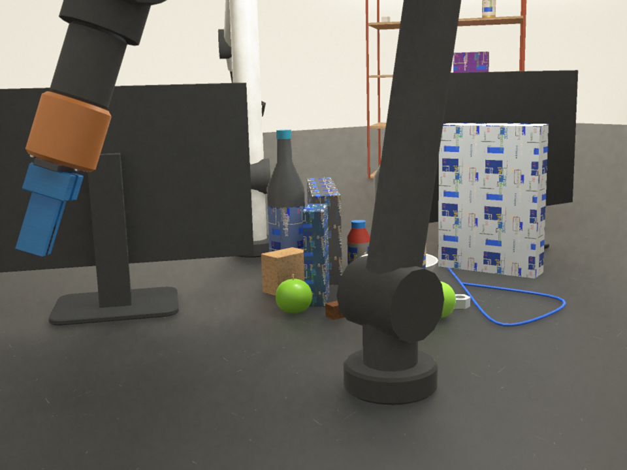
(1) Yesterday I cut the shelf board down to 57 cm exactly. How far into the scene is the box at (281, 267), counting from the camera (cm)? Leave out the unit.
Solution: 139.6
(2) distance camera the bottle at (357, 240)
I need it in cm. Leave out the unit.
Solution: 154.9
